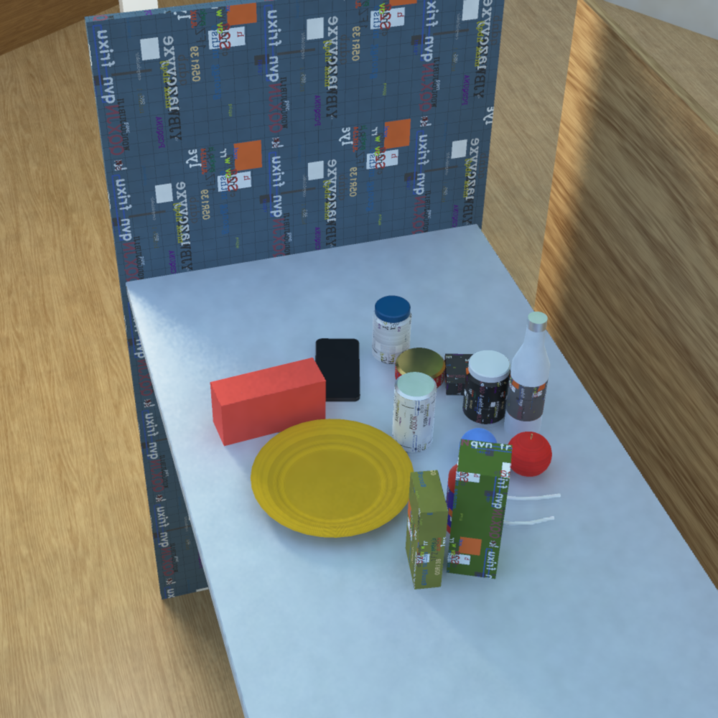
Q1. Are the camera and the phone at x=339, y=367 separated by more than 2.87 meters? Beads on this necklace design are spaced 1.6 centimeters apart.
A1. No

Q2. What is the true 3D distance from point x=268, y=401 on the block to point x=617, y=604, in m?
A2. 0.62 meters

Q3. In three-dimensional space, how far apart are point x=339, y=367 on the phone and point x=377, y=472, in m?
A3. 0.25 meters

